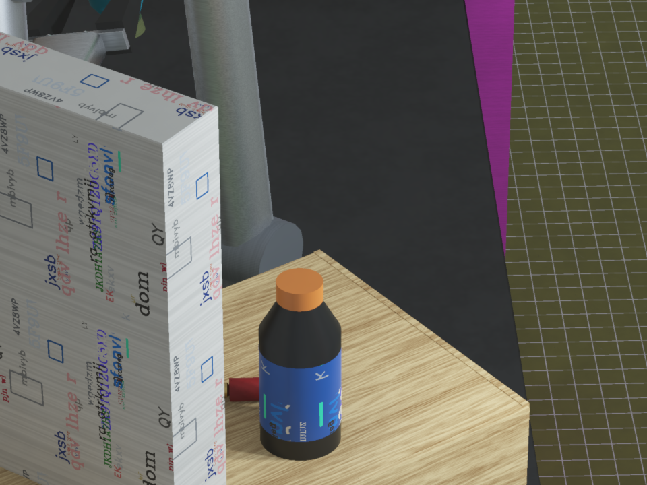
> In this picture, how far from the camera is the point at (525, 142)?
about 4.47m
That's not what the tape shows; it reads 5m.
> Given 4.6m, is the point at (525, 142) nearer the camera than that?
no
